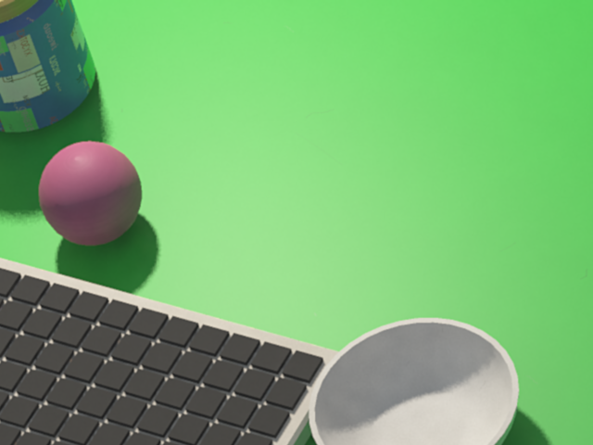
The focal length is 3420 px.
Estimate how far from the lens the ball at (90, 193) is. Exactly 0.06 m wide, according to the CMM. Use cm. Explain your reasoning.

Real size = 6.0 cm (from the question)
Opposite edges: (39, 193), (141, 193)
Apparent size = 141 − 39 = 102 px
Depth = focal length × real size ÷ apparent size = 3420 × 6.0 ÷ 102 = 201.2 cm
